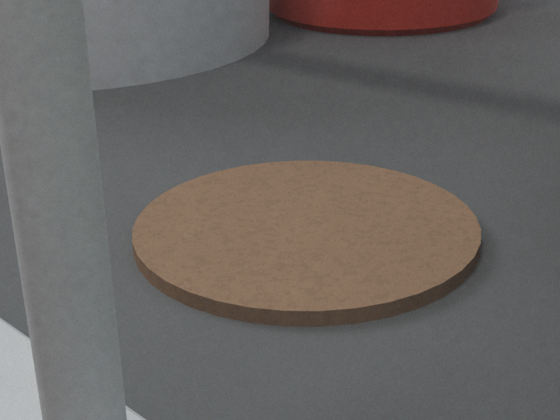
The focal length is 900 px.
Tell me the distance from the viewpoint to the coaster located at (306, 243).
9 inches
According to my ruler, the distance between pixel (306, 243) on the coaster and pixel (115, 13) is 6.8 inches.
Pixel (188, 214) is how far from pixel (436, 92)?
5.9 inches
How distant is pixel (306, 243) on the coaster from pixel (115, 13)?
6.8 inches
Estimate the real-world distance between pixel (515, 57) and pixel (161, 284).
9.7 inches
